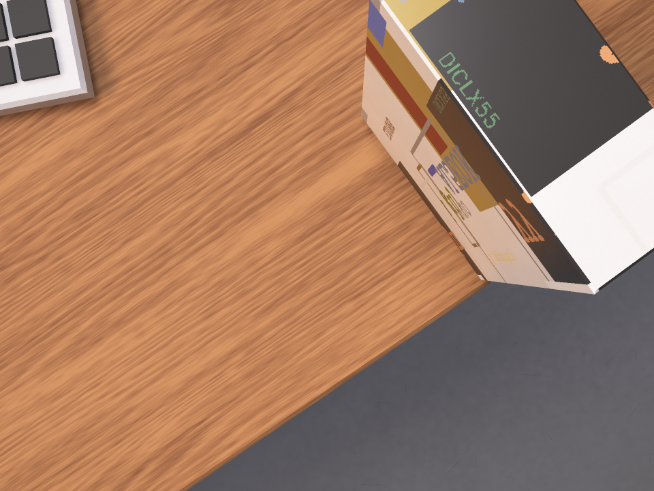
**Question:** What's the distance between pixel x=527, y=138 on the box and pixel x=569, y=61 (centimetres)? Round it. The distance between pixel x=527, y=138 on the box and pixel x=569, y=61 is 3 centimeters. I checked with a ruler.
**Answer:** 3

